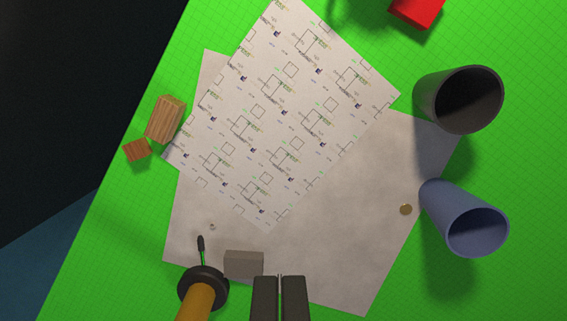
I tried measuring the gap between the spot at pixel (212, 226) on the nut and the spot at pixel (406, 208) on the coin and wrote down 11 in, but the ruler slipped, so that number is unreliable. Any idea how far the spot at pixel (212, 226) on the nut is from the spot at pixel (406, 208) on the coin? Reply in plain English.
About 12.3 in, straight-line.
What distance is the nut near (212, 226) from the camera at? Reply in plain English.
It's about 18.6 in away.
